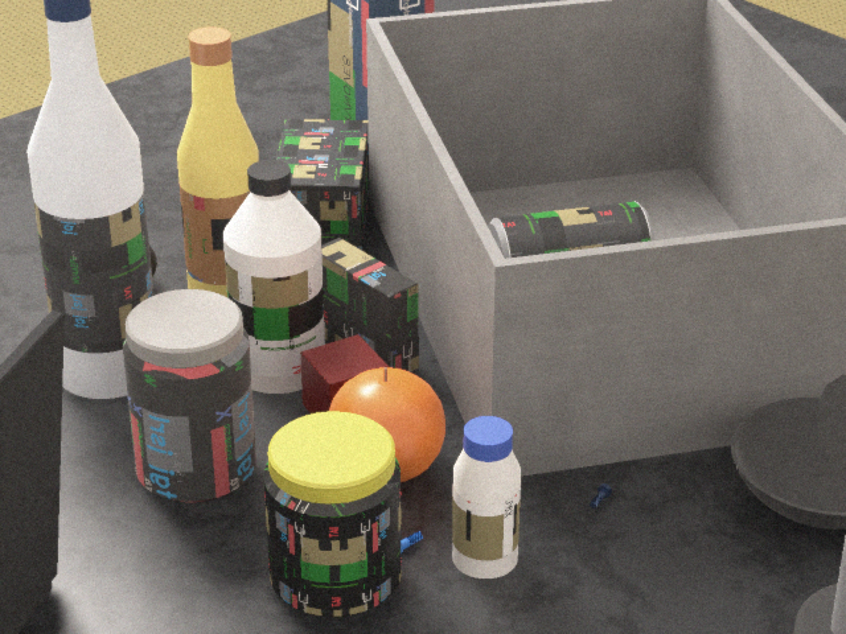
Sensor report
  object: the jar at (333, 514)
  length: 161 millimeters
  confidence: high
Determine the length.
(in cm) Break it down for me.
True span ≈ 16.1 cm, as given
Answer: 16.1 cm
